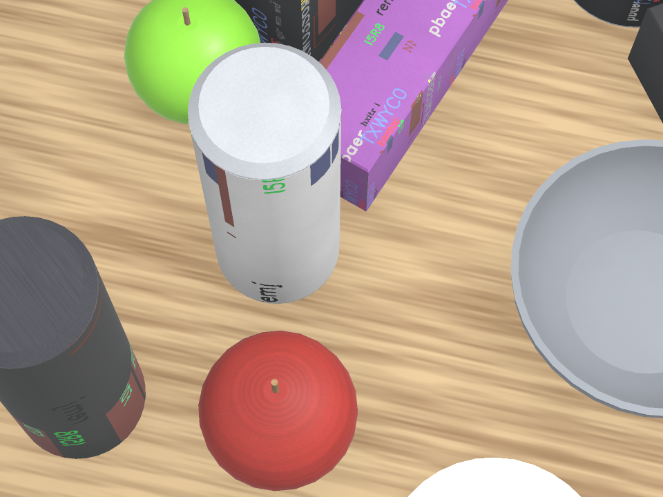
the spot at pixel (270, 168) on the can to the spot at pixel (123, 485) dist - 16.7 cm
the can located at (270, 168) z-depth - 47 cm
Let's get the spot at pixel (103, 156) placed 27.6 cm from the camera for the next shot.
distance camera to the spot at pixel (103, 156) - 61.9 cm
